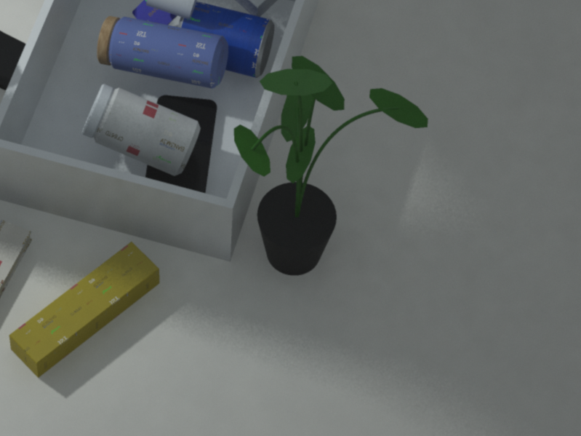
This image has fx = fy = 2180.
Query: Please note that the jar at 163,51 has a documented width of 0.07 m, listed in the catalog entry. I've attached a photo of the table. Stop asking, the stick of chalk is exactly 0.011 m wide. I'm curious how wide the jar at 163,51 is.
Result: The stated value is 0.07 m.
